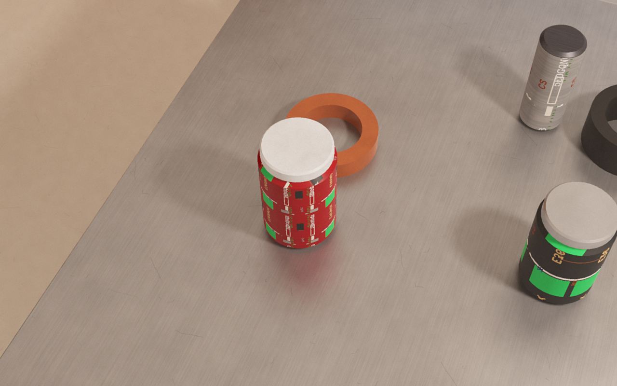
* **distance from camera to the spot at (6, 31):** 2090mm
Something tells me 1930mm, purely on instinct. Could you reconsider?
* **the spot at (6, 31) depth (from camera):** 2090mm
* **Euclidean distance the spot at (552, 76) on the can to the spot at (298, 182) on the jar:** 336mm
